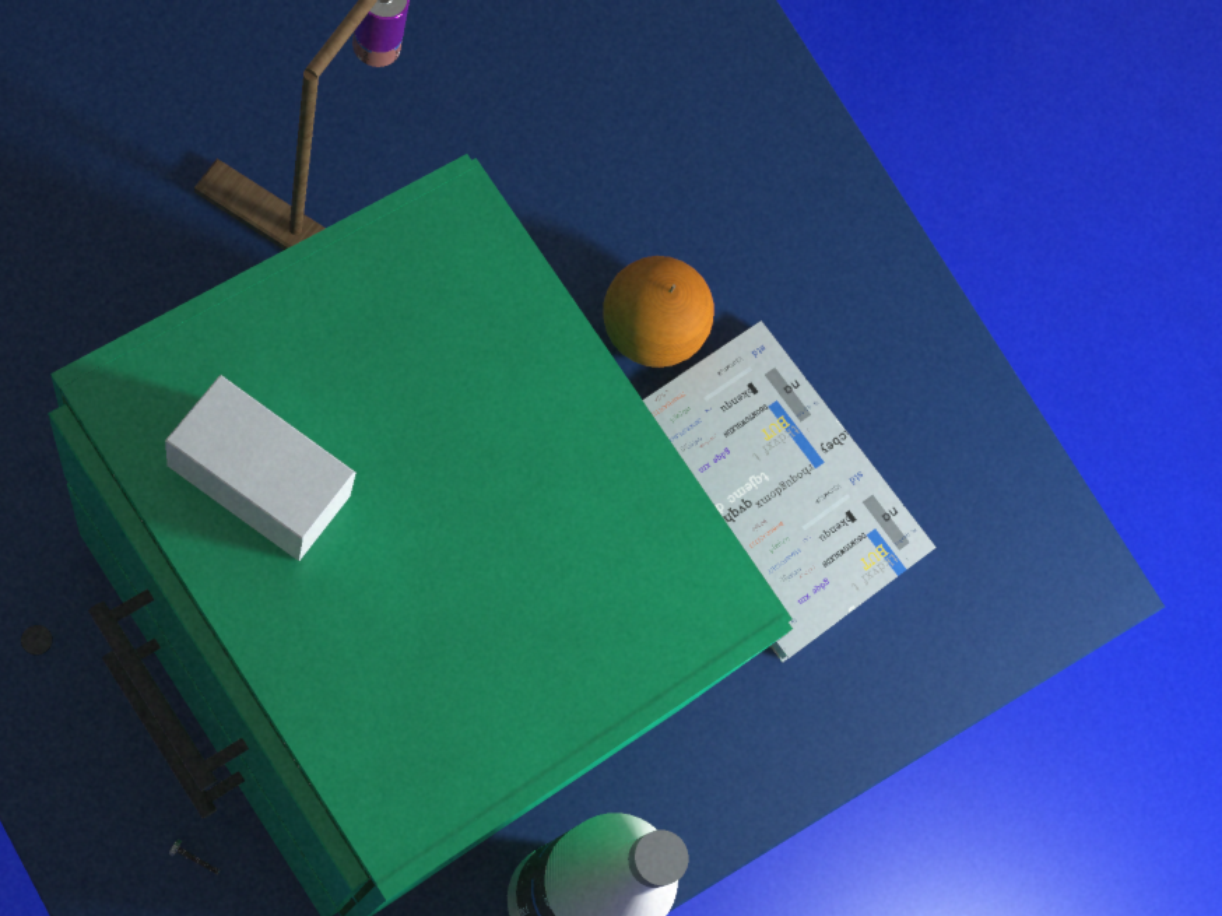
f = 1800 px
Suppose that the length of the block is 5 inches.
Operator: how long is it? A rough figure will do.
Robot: 5 inches
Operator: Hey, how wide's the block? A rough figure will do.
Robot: about 3 inches
